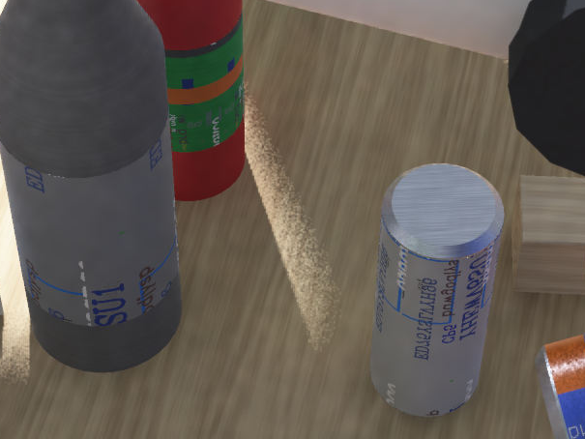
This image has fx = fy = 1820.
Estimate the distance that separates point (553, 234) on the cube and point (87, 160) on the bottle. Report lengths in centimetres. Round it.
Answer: 25 cm
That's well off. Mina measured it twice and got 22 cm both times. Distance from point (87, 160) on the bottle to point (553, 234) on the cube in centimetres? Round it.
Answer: 22 cm
